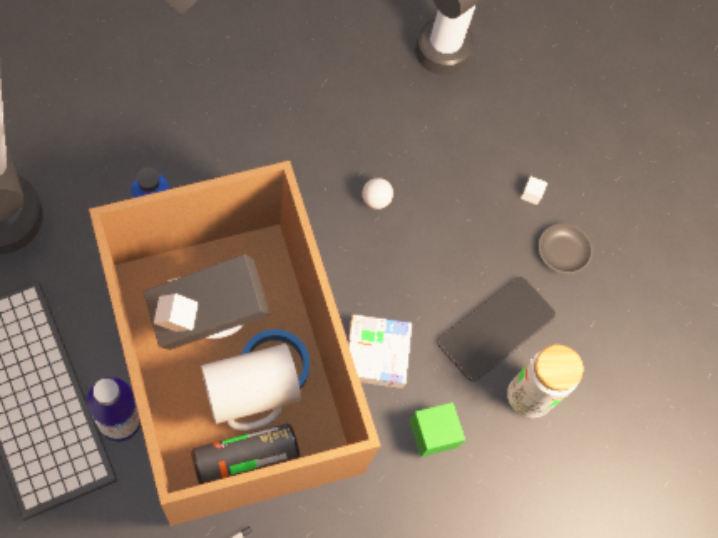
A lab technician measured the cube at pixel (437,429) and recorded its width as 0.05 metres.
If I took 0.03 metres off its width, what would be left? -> That comes to 0.02 metres.
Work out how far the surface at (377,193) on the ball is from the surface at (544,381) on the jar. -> Measured point to point, the surface at (377,193) on the ball and the surface at (544,381) on the jar are 0.3 metres apart.
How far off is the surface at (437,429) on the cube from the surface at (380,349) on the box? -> A string stretched from the surface at (380,349) on the box to the surface at (437,429) on the cube would measure 0.11 metres.
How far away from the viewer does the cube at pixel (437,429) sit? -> The distance between the lens and the cube at pixel (437,429) is 1.11 metres.
